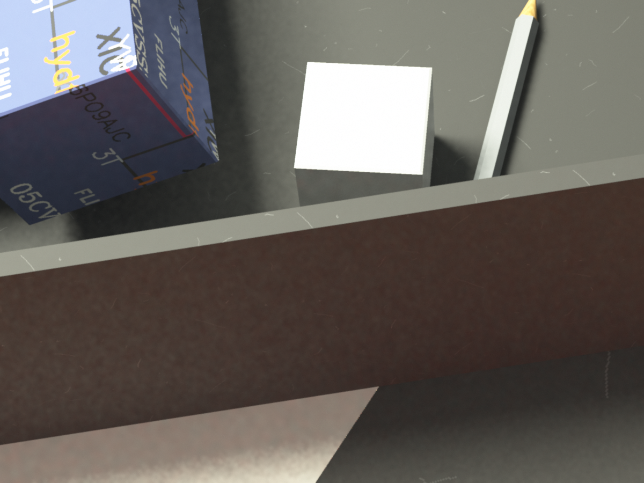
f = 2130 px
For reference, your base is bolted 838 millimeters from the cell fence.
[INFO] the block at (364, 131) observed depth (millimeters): 779
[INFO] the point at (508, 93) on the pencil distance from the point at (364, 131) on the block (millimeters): 78
